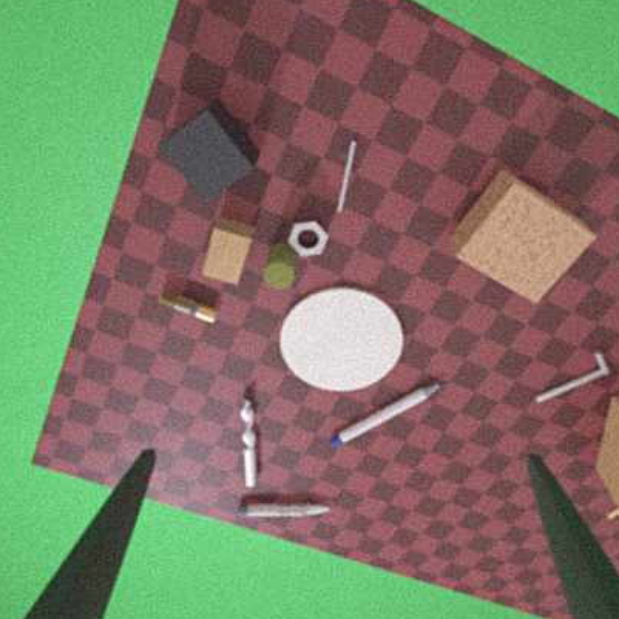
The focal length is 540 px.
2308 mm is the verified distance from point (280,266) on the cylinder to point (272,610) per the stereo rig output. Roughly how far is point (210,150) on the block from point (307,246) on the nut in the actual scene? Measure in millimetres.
105 mm
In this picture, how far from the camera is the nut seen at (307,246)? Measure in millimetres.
405 mm
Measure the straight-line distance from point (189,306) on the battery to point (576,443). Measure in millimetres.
382 mm
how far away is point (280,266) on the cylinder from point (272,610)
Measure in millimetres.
2308 mm
